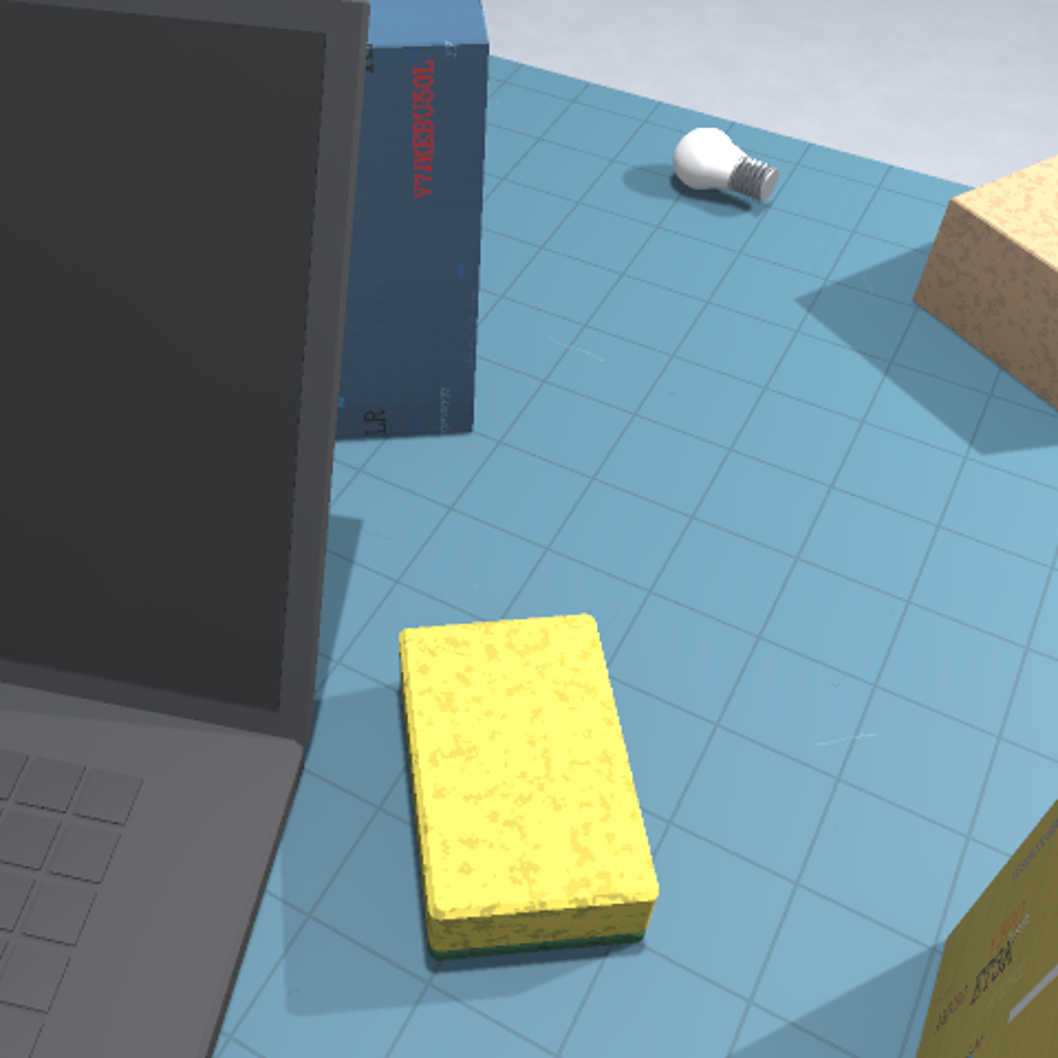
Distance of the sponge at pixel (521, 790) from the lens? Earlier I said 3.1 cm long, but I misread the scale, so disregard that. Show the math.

Actual span ≈ 10.0 cm
Edges: (511, 620), (546, 949)
Span in the image = √((546 − 511)² + (949 − 620)²) = 331 px
Focal length ≈ 1250 px
Depth = focal length × actual span / span in the image = 1250 × 10.0 / 331 = 37.8 cm
